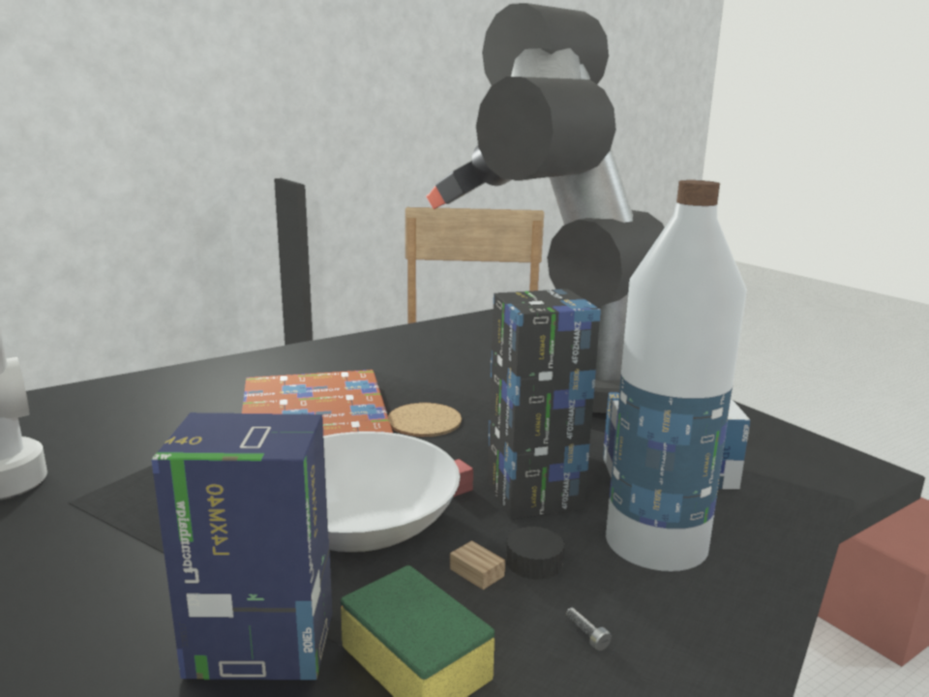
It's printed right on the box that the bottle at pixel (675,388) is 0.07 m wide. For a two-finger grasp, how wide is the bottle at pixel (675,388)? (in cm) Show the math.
Real size = 7.0 cm (your figure)
Answer: 7.0 cm
